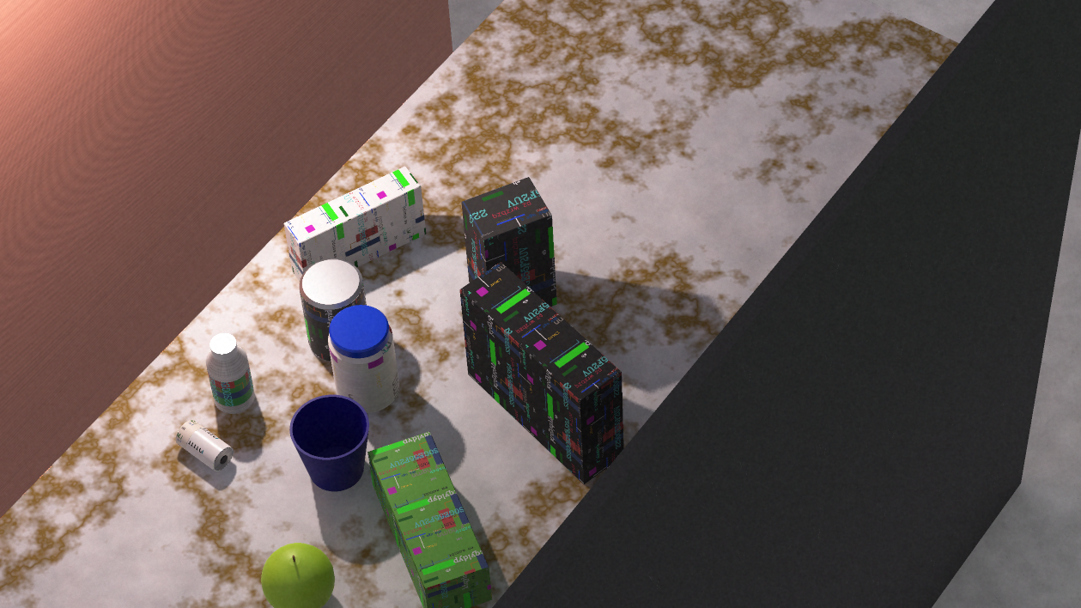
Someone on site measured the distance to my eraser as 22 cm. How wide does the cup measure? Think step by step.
Distance ≈ 320.1 cm
Opposite edges: (294, 443), (367, 443)
Span in the image = 367 - 294 = 73 px
Focal length ≈ 2820 px
Physical span = distance * span in the image / focal length = 320.1 * 73 / 2820 = 8.3 cm
